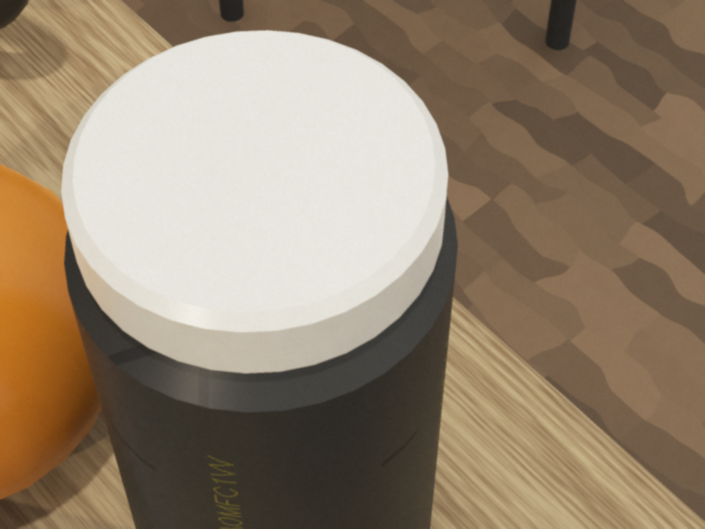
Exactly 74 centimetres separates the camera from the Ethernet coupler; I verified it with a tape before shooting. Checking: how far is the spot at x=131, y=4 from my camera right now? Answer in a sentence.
I'd estimate 171.4 centimetres.

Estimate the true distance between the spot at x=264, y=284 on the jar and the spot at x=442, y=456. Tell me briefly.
Approximately 13.9 centimetres.

